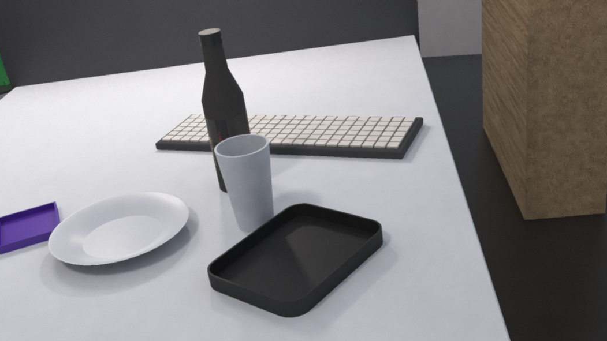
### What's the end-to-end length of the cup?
0.12 m

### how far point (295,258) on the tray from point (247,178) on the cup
0.12 m

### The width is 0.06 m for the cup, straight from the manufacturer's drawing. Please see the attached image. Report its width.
0.06 m

